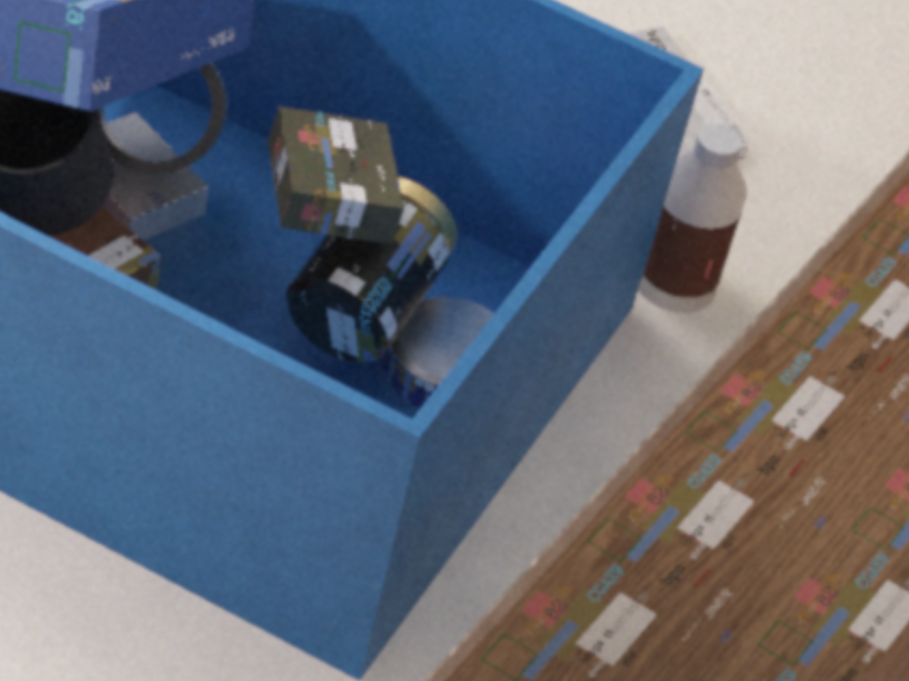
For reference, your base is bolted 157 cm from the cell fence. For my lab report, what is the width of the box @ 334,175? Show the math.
Distance from the camera ≈ 216.8 cm
Endpoints: (271, 166), (399, 185)
Size in pixels = √((399 − 271)² + (185 − 166)²) = 129 px
Focal length ≈ 3380 px
Actual size = distance from the camera × size in pixels / focal length = 216.8 × 129 / 3380 = 8.3 cm
